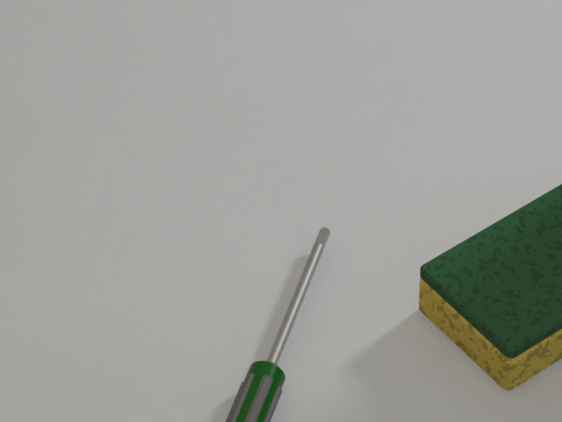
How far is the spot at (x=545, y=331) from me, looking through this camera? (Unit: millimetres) 768 mm
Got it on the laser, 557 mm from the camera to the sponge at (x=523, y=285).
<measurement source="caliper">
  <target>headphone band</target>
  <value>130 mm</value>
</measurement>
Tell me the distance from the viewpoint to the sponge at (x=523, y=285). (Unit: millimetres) 557 mm
